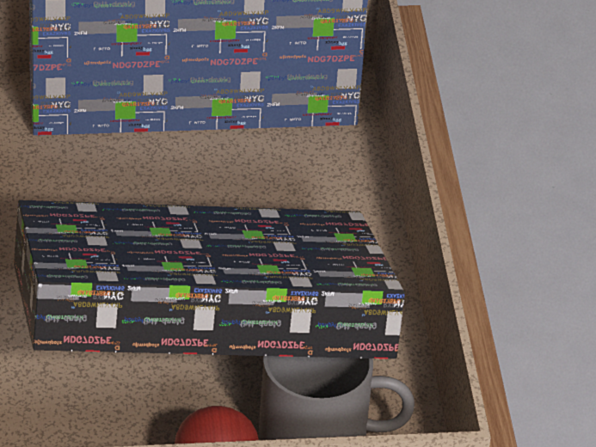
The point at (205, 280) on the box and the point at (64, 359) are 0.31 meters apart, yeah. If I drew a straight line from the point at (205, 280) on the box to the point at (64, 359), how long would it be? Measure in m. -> 0.31 meters
